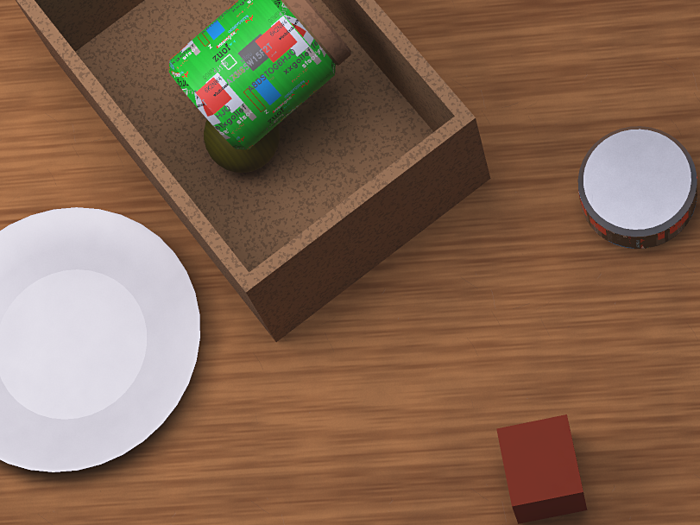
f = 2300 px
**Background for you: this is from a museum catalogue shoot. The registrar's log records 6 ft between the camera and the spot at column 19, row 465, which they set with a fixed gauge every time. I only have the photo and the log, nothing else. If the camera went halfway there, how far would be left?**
3 ft.

